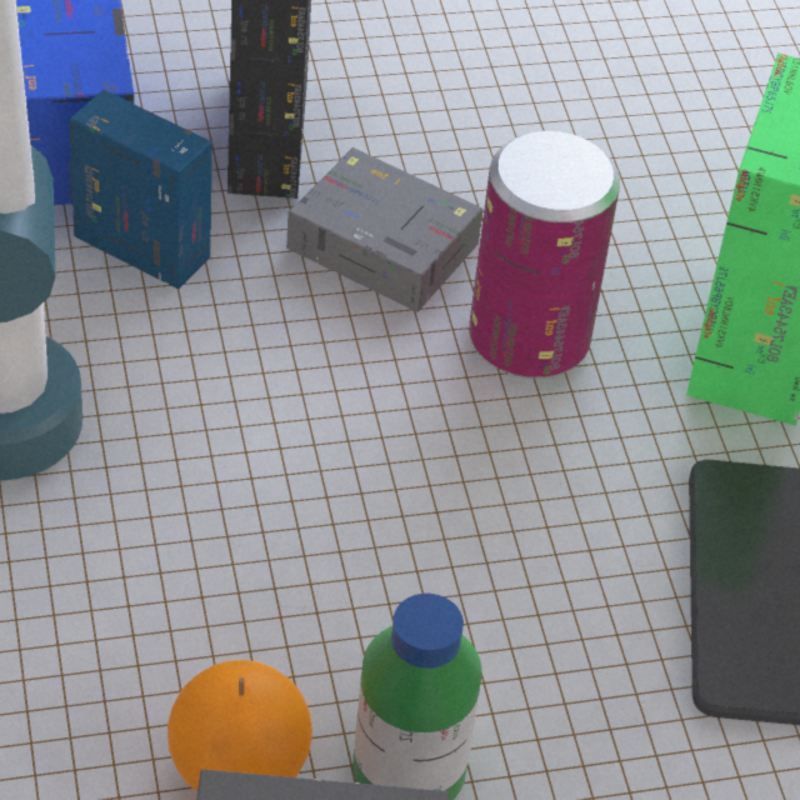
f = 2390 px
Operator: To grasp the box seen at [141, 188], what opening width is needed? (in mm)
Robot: 81mm
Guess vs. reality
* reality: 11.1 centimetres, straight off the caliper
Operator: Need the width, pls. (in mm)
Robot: 111mm
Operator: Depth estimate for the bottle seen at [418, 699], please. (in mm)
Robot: 1385mm
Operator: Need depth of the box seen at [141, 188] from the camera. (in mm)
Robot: 1695mm
